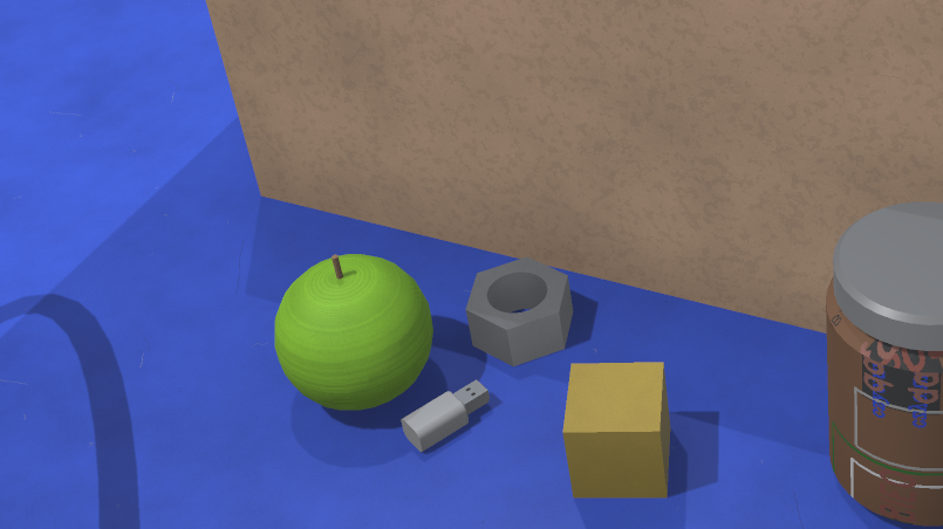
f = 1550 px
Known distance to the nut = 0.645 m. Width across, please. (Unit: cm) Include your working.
Distance from the camera ≈ 64.5 cm (as stated)
Edges: (469, 321), (571, 301)
Size in pixels = √((571 − 469)² + (321 − 301)²) = 104 px
Actual size = distance from the camera × size in pixels ÷ focal length = 64.5 × 104 ÷ 1550 = 4.3 cm
